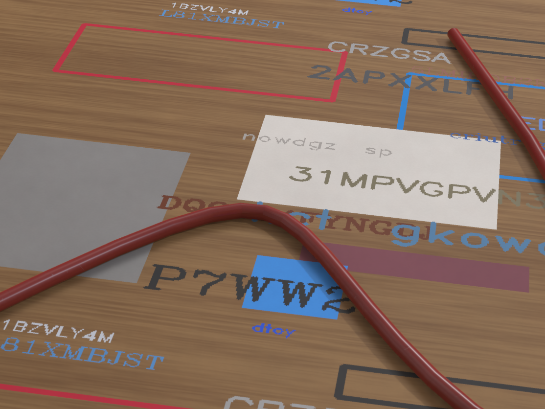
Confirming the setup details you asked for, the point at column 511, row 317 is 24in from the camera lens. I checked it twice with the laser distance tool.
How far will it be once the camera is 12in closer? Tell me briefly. Going by the figure you gave, it's 12in.
